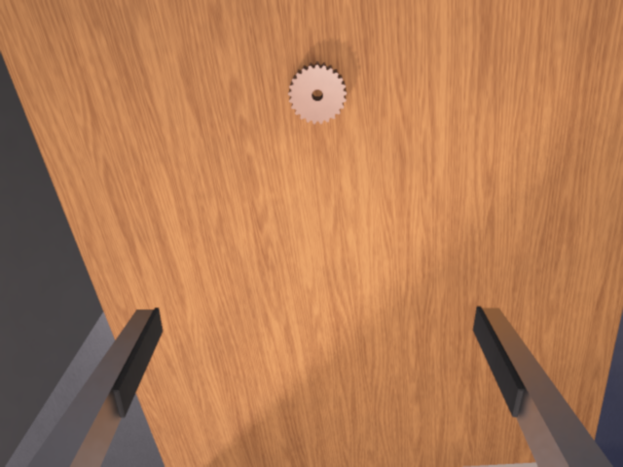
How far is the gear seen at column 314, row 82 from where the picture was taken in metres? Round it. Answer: 0.39 meters.
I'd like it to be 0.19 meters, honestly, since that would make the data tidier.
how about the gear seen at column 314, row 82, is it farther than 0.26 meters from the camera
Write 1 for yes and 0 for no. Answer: 1
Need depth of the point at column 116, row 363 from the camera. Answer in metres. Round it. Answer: 0.13 meters.
